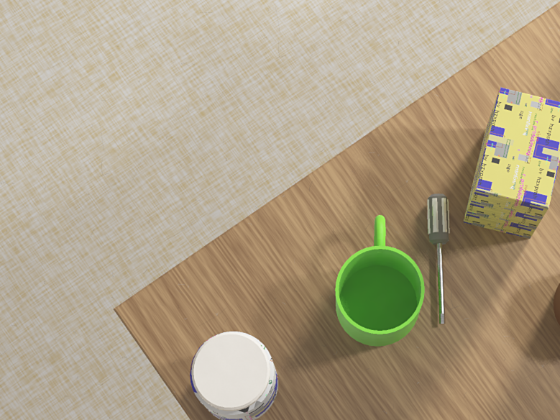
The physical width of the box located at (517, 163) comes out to 0.07 meters.
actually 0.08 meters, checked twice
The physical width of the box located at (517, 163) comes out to 0.08 meters.
